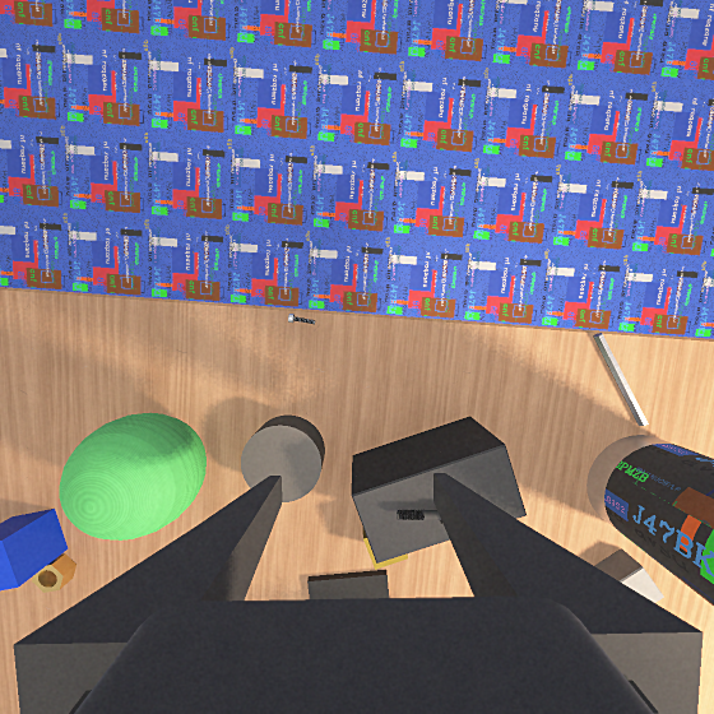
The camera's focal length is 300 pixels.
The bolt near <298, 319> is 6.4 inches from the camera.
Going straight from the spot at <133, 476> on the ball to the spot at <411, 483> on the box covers 4.6 inches.
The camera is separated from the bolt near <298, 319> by 6.4 inches.
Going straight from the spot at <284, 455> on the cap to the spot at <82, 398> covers 4.9 inches.
